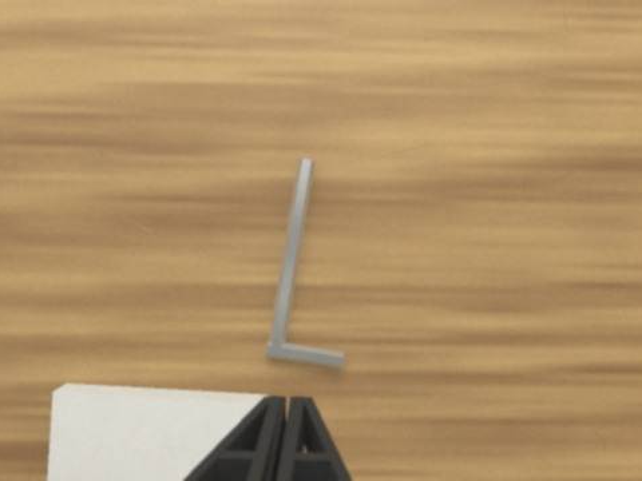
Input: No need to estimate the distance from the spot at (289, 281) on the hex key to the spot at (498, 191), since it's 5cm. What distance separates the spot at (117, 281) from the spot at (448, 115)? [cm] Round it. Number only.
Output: 8
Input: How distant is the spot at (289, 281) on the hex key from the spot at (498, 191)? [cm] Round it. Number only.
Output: 5
